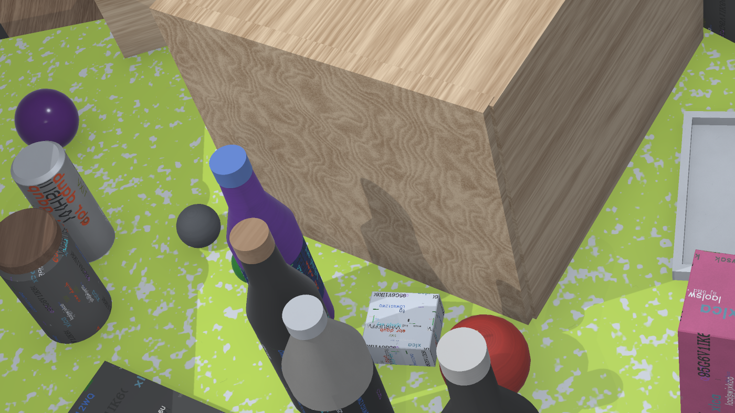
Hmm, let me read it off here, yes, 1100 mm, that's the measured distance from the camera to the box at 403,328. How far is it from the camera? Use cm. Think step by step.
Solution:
Distance from the camera = 110.0 cm (your figure)
Answer: 110.0 cm
